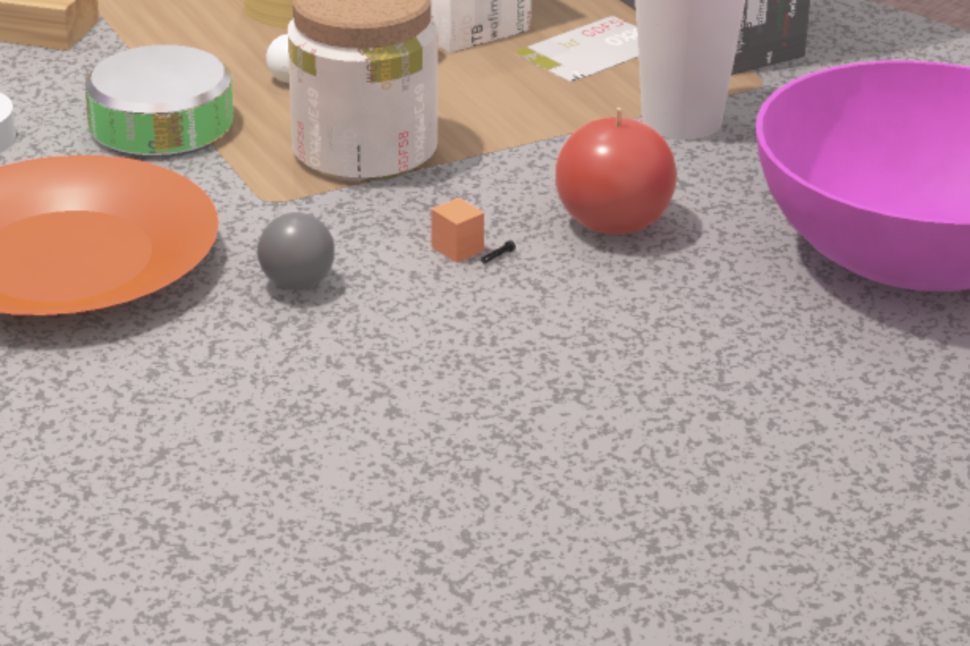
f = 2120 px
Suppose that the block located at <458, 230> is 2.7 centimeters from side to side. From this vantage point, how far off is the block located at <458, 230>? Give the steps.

True span ≈ 2.7 cm (from the question)
Opposite edges: (432, 230), (483, 230)
Span in pixels = 483 - 432 = 51 px
Depth = focal length × true span / span in pixels = 2120 × 2.7 / 51 = 112.2 cm
